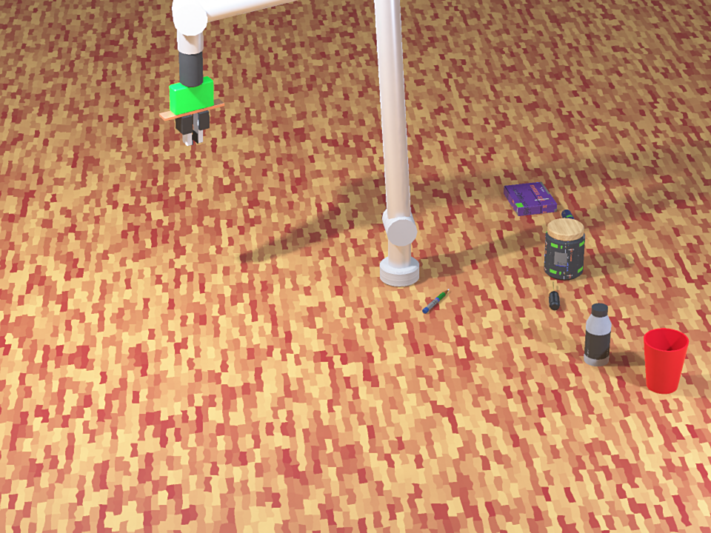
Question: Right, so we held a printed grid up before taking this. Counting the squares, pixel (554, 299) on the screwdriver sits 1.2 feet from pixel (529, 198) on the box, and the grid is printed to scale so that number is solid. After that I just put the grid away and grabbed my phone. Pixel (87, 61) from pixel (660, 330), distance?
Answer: 5.5 feet

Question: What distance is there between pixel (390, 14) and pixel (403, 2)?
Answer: 4.7 feet

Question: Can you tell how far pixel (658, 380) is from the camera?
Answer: 8.5 feet

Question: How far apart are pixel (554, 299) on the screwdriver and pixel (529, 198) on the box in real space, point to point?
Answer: 1.2 feet

